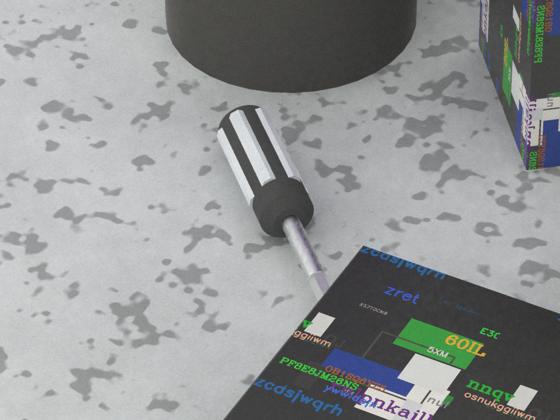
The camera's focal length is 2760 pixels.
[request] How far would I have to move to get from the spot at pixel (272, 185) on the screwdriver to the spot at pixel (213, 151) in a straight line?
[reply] They're about 4.1 centimeters apart.
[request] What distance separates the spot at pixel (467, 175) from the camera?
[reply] The depth is 77.8 centimeters.
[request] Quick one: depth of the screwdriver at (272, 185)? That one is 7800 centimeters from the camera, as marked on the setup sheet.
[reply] That 7800 centimeters doesn't fit this picture. I'd estimate 75.2 centimeters.
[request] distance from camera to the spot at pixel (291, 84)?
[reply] About 80.6 centimeters.
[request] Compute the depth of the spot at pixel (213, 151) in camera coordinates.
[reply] Looks like 78.8 centimeters.
